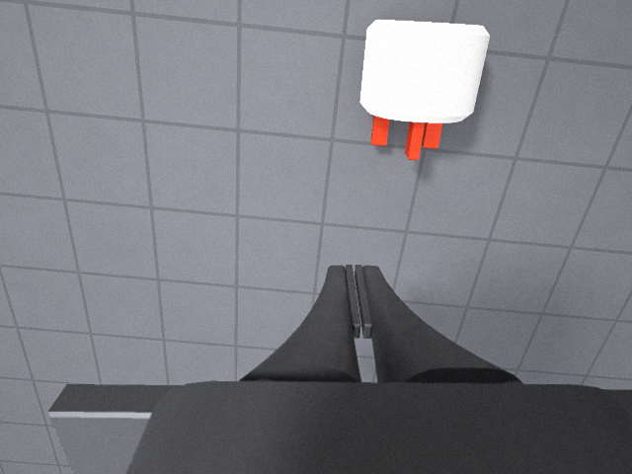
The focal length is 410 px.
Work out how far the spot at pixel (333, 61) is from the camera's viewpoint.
17 cm, roughly.
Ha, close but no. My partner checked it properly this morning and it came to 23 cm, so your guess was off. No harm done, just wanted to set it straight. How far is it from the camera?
That's given as 23 cm.
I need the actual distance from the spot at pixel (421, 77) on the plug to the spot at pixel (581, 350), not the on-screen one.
I get 26 cm.
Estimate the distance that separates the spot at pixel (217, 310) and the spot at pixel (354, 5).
It comes to 22 cm.
